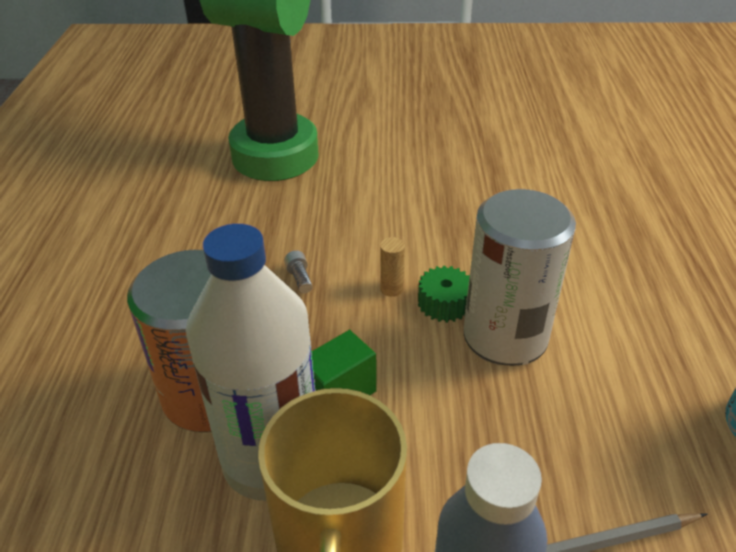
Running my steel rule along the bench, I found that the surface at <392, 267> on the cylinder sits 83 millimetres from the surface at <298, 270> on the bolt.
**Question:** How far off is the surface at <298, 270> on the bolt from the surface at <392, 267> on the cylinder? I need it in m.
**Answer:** 0.083 m

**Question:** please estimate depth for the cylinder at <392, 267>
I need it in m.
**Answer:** 0.564 m

